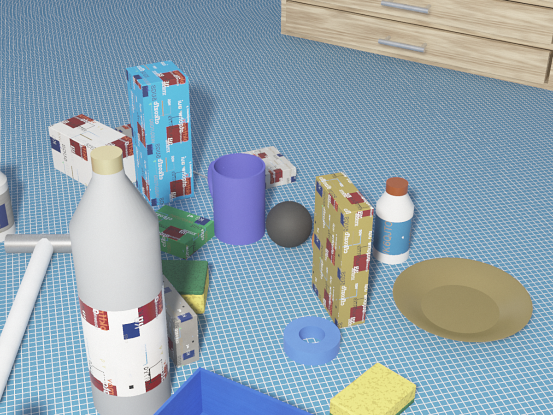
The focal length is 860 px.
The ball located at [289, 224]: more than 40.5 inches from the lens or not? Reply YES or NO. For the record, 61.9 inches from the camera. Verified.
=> YES
